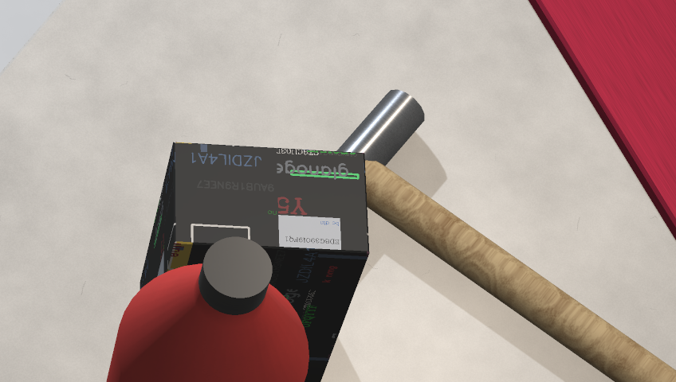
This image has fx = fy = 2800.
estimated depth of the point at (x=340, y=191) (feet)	5
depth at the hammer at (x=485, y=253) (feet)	5
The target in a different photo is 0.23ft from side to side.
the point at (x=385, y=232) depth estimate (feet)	5
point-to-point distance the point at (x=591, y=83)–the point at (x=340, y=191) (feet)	1
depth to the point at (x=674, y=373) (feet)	5
